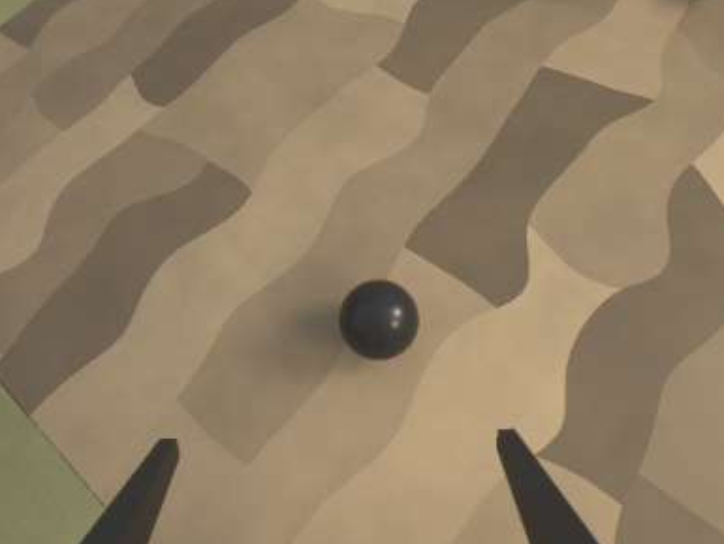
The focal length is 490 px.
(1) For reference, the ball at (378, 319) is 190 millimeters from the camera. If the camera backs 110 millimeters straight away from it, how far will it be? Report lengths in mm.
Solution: 300 millimeters
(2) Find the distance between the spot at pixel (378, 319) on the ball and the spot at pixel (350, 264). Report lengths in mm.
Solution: approx. 55 millimeters
